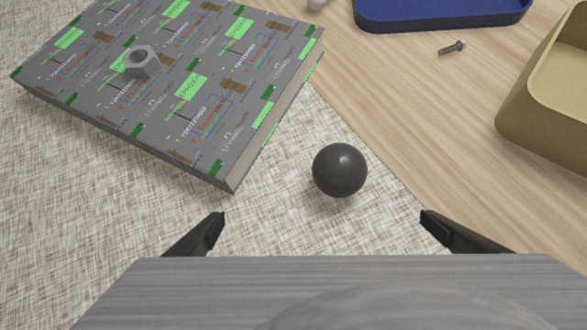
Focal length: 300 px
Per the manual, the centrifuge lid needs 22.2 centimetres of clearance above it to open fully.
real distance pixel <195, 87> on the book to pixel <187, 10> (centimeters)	10.3
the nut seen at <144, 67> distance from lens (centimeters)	24.5
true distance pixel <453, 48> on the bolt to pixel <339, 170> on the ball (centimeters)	17.8
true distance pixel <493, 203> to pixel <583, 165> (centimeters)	6.6
